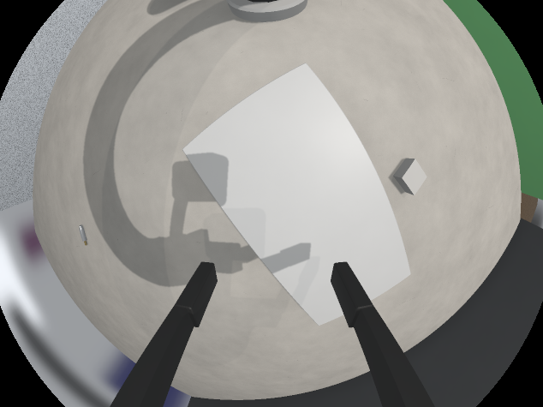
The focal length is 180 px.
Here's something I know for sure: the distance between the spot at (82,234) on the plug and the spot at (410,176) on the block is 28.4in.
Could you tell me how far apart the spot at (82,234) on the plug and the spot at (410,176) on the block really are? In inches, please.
28.4
